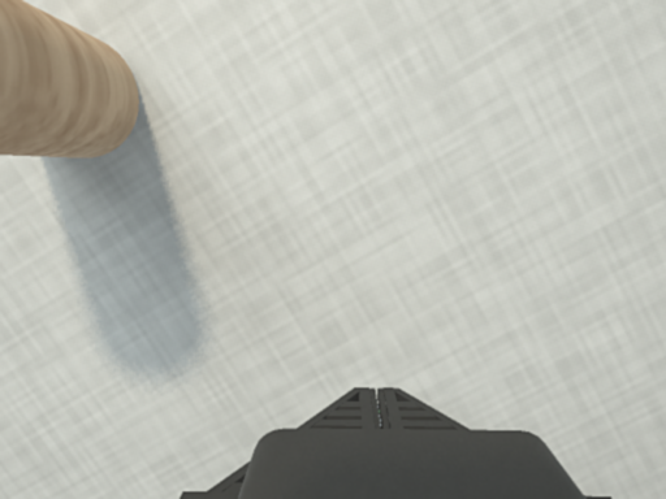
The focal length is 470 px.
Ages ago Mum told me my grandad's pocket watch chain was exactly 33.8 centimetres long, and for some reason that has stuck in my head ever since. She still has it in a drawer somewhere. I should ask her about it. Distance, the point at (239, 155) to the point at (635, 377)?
15.4 centimetres.
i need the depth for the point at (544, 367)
16.1 centimetres.
